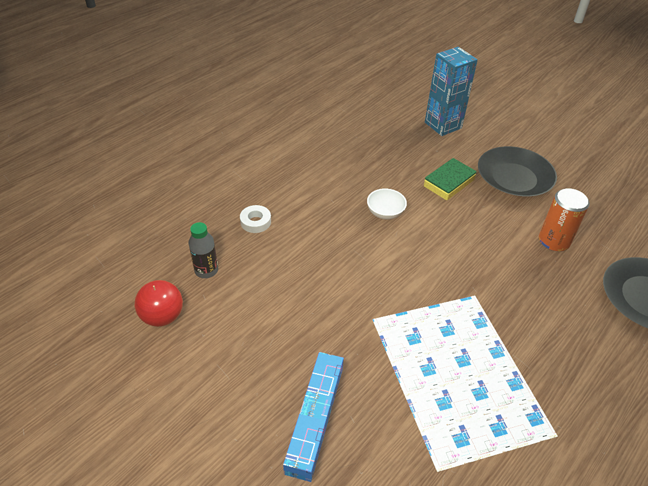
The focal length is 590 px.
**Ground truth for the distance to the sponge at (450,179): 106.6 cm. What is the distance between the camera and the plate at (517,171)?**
That's 111.3 cm.

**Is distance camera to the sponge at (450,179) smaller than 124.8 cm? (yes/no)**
yes

